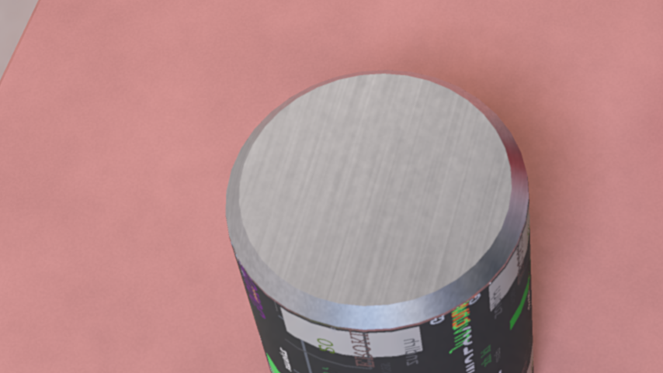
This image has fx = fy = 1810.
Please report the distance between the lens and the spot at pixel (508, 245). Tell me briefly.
42.7 cm from the camera.
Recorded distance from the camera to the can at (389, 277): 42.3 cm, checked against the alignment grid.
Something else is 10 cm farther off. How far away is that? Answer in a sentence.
That comes to 52.3 cm.
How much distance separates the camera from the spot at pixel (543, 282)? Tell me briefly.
54.2 cm.
